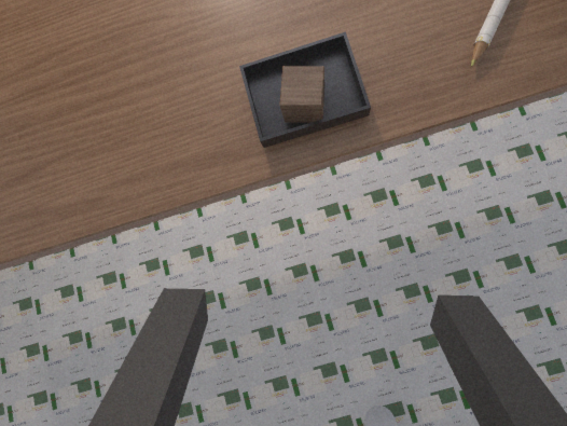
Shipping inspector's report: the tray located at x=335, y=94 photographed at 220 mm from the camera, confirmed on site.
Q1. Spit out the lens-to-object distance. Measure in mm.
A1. 220 mm.

